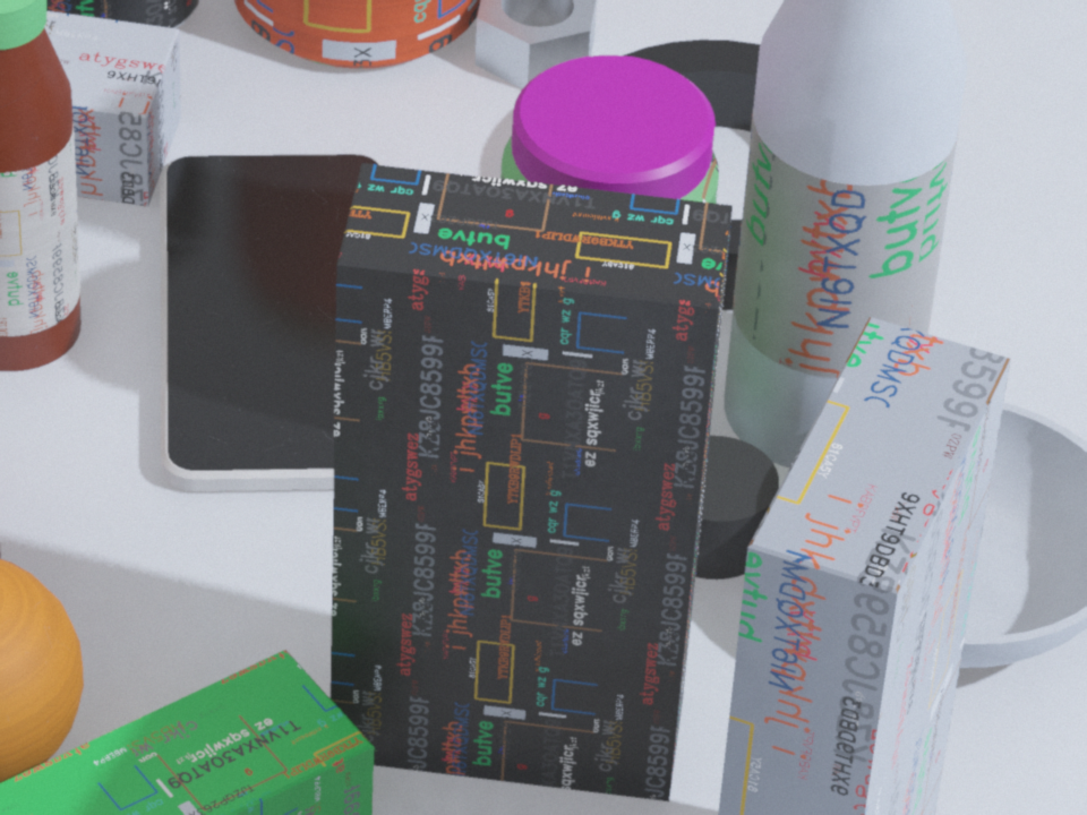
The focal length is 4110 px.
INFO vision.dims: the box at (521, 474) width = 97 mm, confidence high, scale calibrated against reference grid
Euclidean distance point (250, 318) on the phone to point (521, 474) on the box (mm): 230
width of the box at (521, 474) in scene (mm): 97
